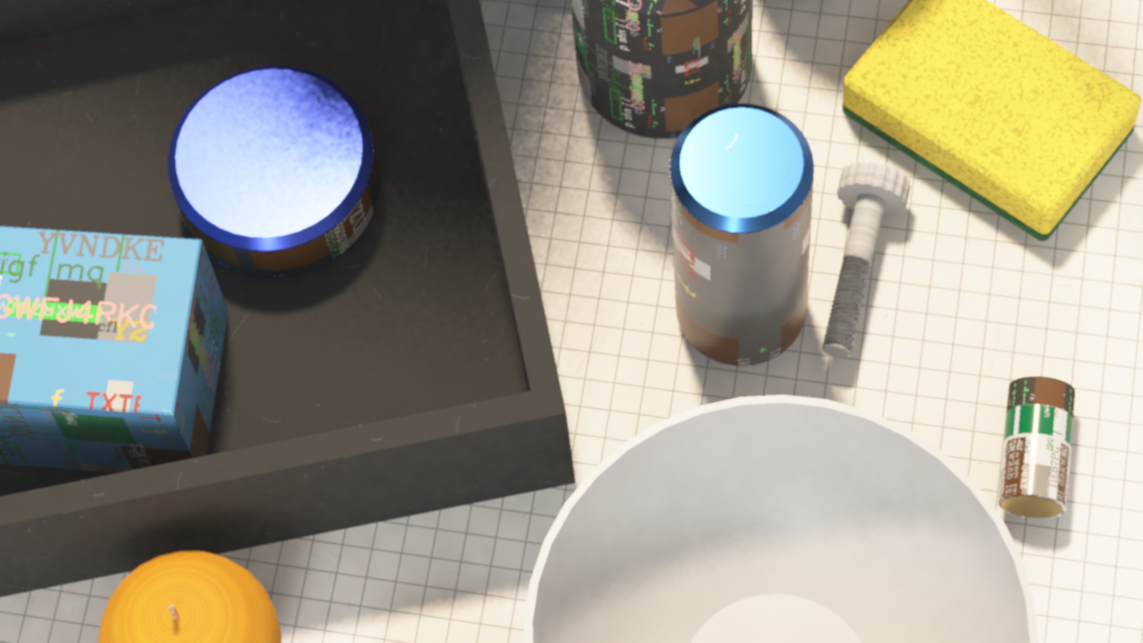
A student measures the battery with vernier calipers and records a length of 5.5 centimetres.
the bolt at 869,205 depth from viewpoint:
121.9 centimetres
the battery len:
5.5 centimetres
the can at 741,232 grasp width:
5.1 centimetres
